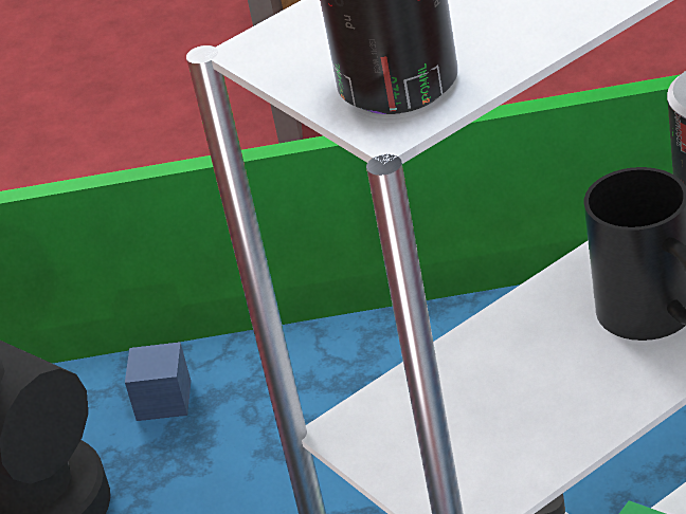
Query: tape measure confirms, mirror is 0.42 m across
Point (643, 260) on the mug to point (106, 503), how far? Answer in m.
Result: 0.62 m
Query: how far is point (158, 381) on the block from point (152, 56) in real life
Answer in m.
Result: 2.31 m
